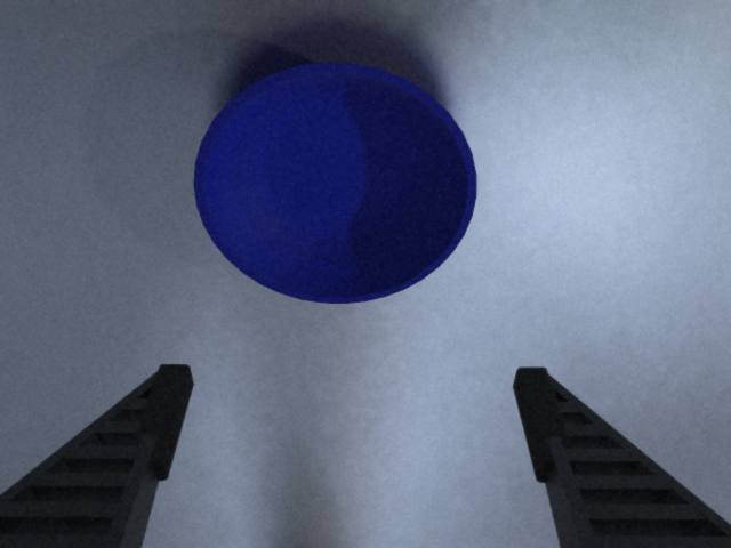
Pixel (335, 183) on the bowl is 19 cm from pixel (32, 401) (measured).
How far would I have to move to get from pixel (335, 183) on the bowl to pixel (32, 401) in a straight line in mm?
It comes to 190 millimetres.
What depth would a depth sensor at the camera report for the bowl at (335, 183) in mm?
The depth is 211 millimetres.
